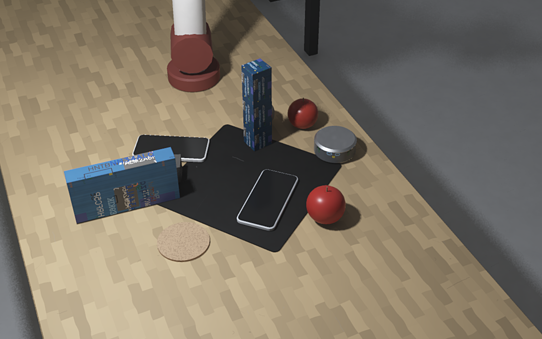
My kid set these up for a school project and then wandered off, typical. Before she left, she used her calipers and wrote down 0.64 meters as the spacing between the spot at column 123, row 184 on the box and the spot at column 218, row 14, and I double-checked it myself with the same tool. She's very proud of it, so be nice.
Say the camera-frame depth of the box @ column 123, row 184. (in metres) about 1.13 meters
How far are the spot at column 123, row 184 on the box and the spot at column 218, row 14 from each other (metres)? 0.64 meters
